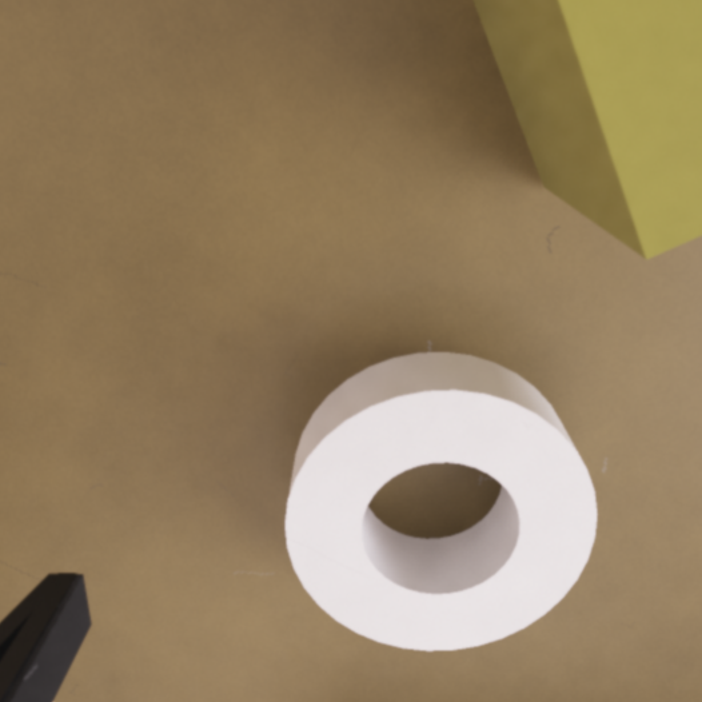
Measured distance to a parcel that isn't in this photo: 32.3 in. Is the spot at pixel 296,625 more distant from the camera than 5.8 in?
Yes.
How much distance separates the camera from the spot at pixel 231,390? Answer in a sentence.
I'd estimate 6.1 in.
